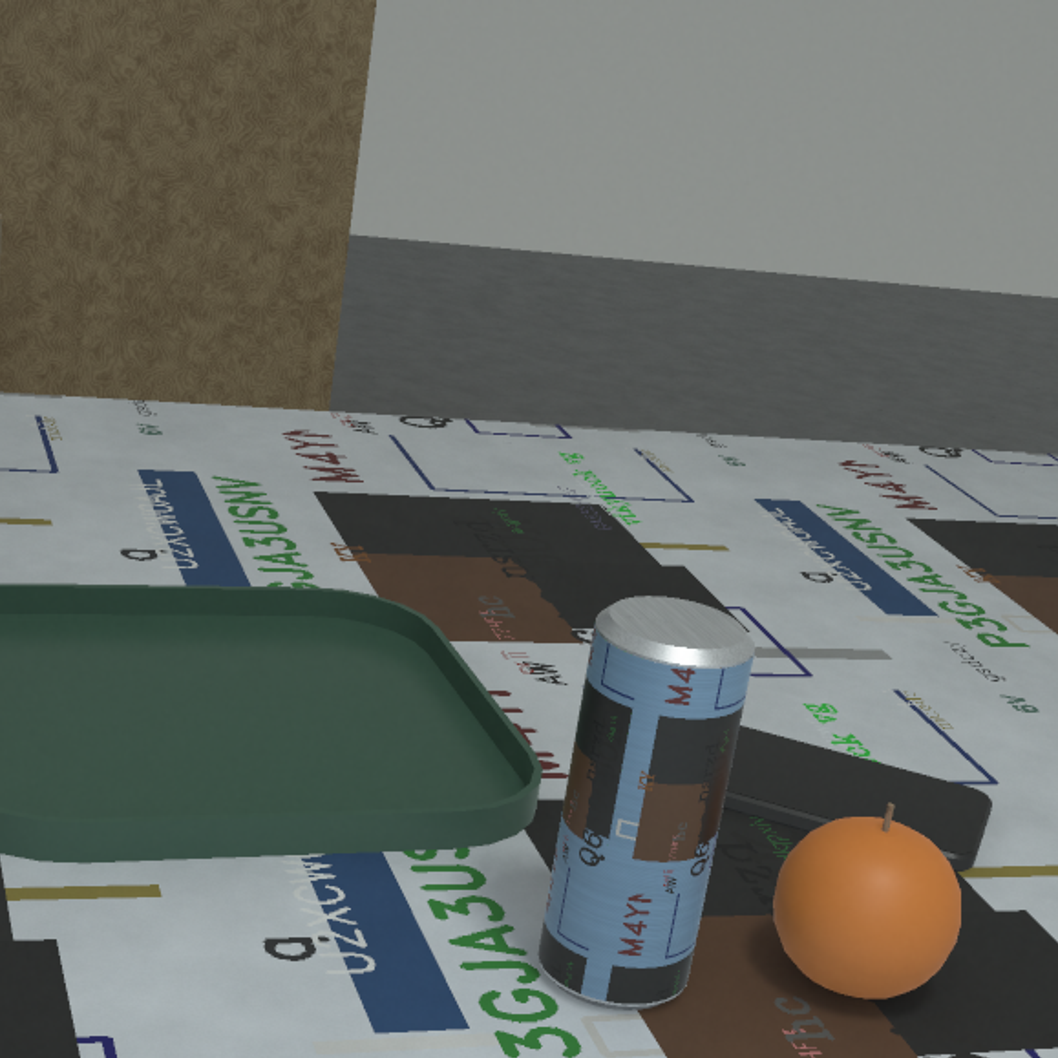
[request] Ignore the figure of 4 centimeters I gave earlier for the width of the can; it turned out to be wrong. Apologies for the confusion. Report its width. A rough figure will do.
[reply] About 5 centimeters.
